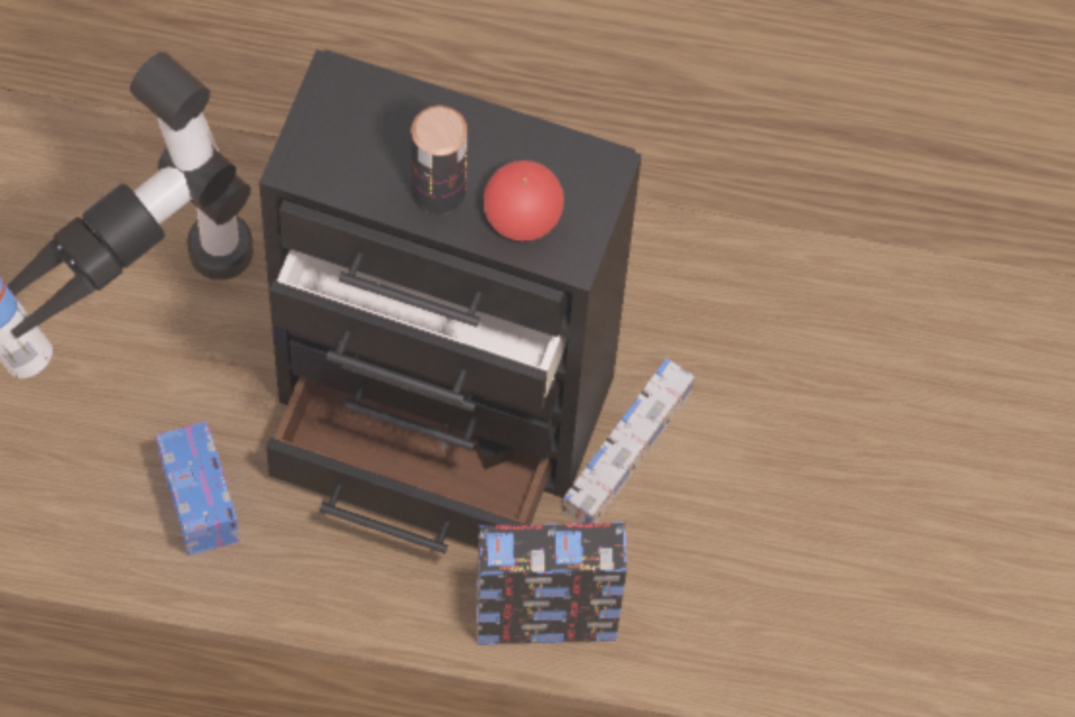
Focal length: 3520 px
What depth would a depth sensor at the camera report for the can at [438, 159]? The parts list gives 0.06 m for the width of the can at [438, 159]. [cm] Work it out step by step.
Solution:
Physical size: about 6.0 cm (as stated)
Edges: (413, 160), (465, 160)
Apparent size = 465 - 413 = 52 px
Distance from the camera = focal length * physical size / apparent size = 3520 * 6.0 / 52 = 406.2 cm
